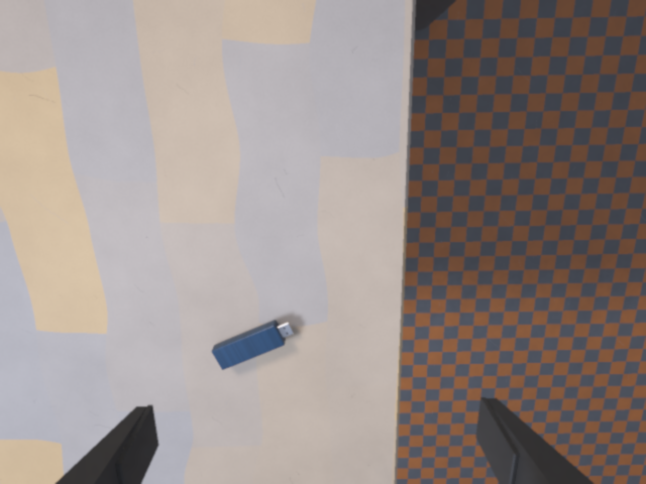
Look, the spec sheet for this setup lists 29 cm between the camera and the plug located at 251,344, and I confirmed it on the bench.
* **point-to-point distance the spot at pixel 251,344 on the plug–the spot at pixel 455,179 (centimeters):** 109.4
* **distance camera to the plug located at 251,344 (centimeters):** 29
